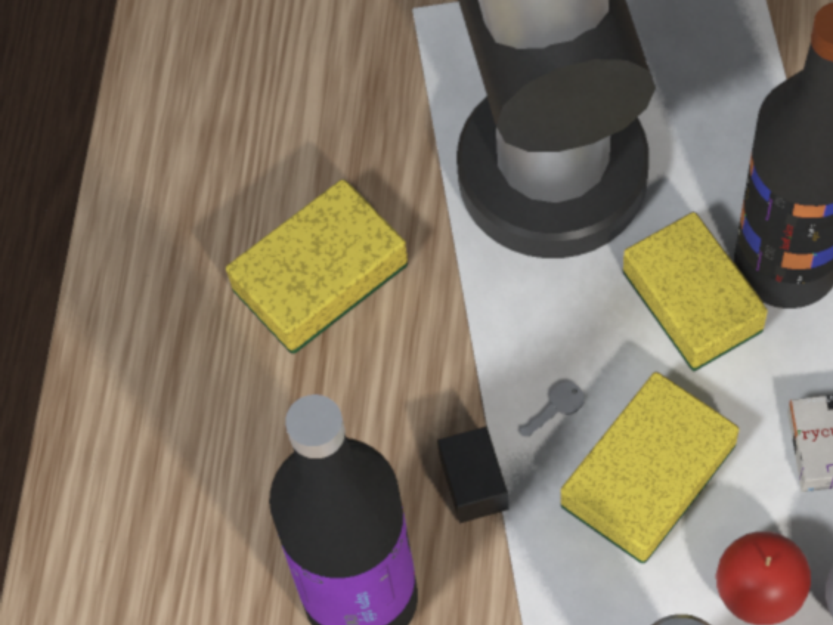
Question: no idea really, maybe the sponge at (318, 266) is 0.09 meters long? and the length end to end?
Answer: 0.11 meters

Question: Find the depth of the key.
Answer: 1.45 meters

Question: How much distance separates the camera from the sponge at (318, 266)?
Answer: 1.46 meters

